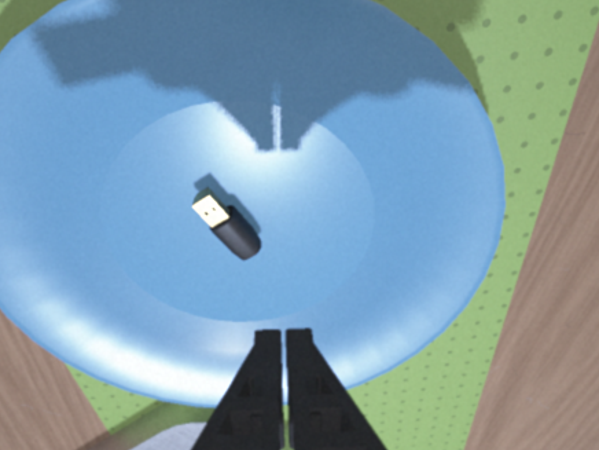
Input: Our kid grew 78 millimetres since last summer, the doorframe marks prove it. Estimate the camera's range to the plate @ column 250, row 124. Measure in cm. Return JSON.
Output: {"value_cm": 15.5}
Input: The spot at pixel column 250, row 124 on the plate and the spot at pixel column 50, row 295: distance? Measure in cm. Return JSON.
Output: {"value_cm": 10.9}
